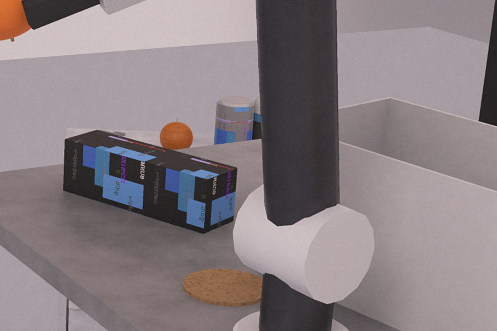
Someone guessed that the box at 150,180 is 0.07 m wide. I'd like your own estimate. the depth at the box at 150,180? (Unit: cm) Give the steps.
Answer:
Real size ~ 8.9 cm
Endpoints: (139, 214), (158, 146)
Size in pixels = sqrt((158 - 139)**2 + (214 - 146)**2) = 71 px
Focal length ~ 1280 px
Distance from the camera = focal length * real size / size in pixels = 1280 * 8.9 / 71 = 160.5 cm
